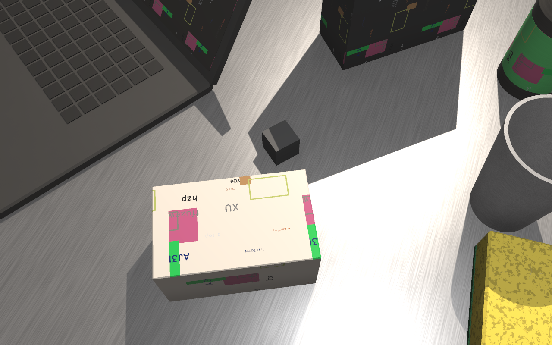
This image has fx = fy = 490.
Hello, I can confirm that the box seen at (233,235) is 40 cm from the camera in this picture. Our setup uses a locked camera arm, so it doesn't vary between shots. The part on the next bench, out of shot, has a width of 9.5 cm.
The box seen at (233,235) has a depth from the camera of 40 cm.
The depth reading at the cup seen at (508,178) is 39.9 cm.
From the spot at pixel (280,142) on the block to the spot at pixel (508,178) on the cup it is 21 cm.
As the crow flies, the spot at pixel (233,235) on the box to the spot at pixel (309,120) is 19.2 cm.
